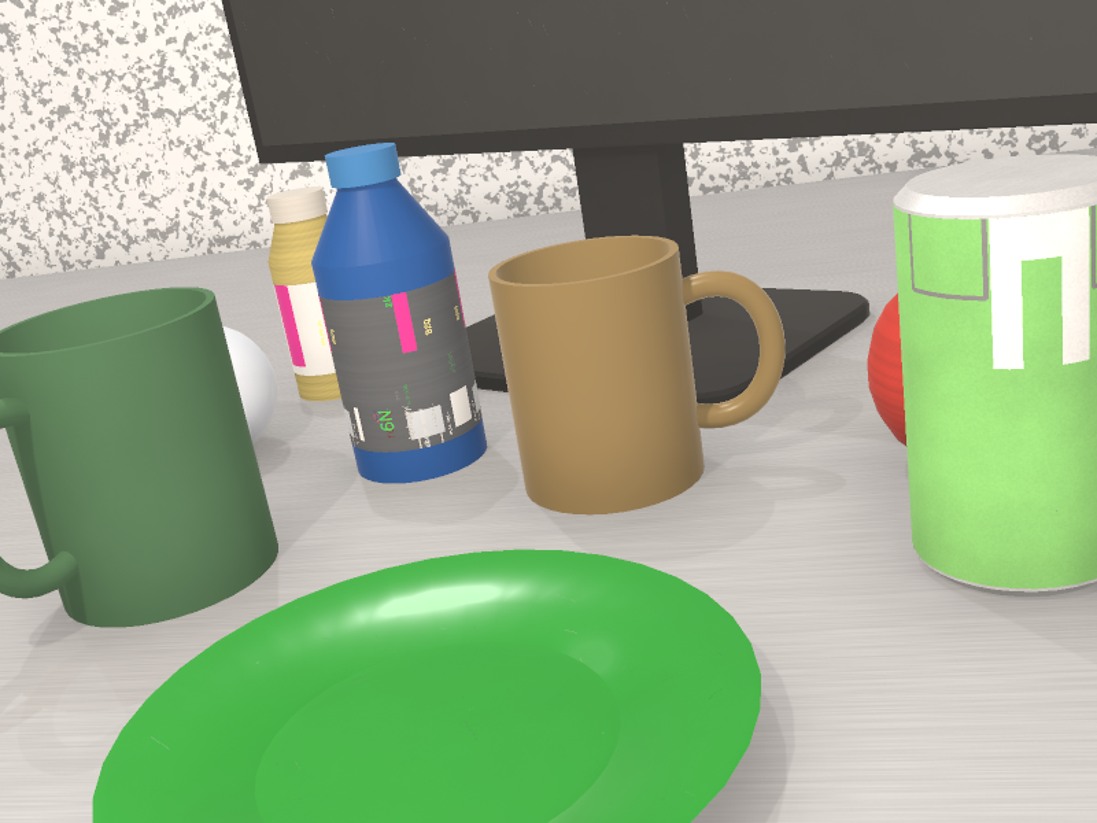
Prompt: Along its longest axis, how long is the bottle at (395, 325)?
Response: Around 5.6 inches, longest side.

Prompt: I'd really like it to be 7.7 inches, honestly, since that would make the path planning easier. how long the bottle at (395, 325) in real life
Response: Roughly 5.6 inches at its longest.

